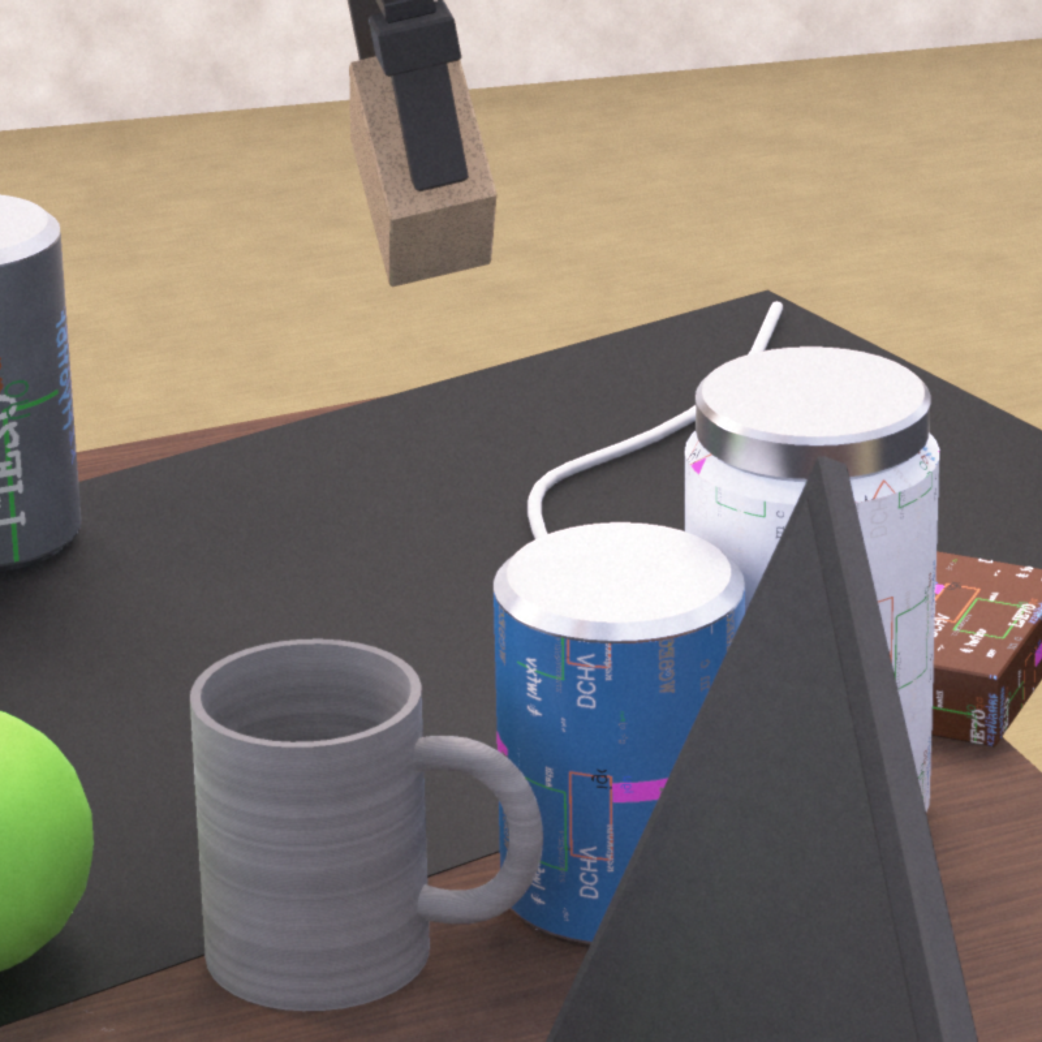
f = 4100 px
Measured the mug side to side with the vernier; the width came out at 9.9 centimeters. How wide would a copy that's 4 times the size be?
39.6 centimeters
